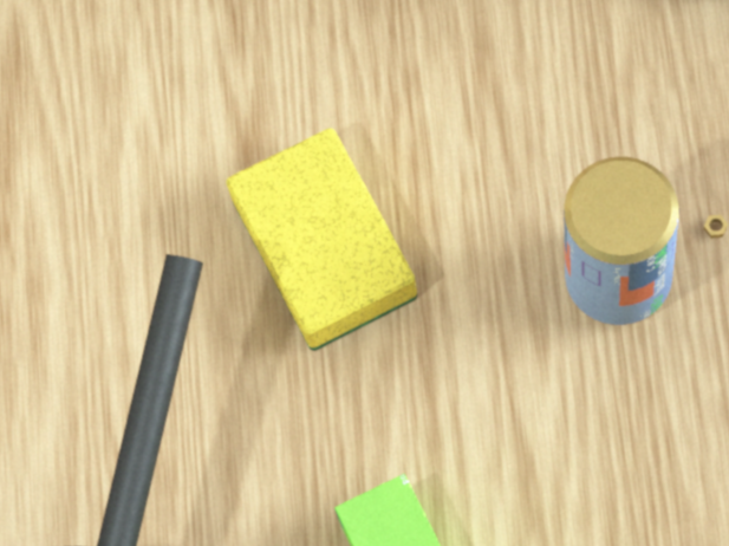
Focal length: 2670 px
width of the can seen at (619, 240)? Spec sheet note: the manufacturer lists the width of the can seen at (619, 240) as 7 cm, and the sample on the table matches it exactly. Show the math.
Physical size ~ 7.0 cm (as stated)
No estimate is needed, so the answer is 7.0 cm.
